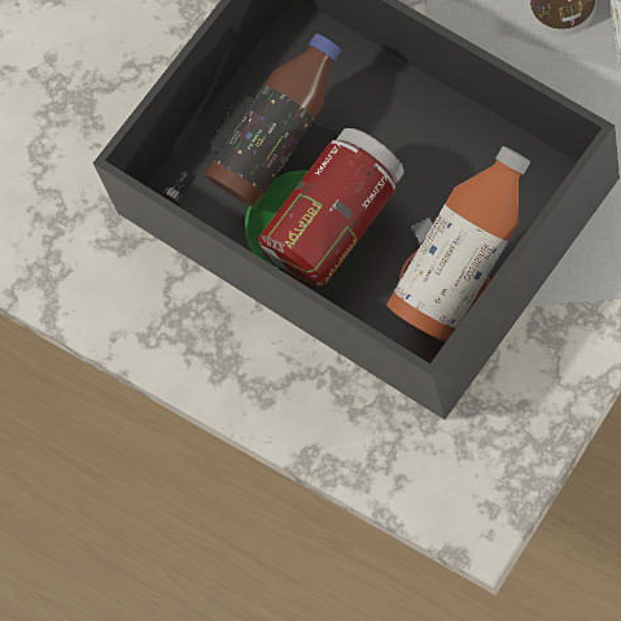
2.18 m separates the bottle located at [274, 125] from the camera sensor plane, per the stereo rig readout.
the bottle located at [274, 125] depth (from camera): 2.18 m
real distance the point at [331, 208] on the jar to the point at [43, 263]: 0.26 m
